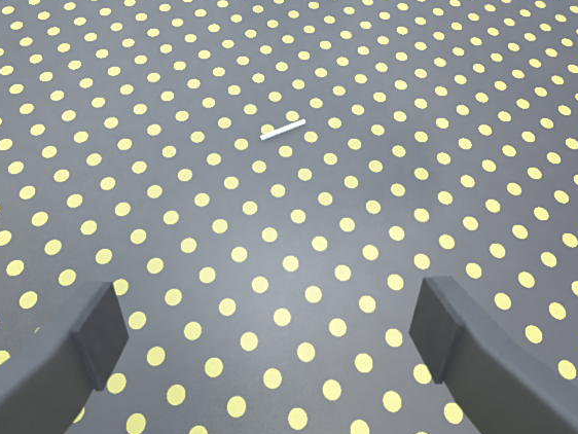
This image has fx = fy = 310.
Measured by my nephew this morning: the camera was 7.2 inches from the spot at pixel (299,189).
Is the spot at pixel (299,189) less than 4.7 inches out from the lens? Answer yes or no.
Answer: No.
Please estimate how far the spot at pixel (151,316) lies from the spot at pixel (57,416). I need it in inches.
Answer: 3.2 inches.
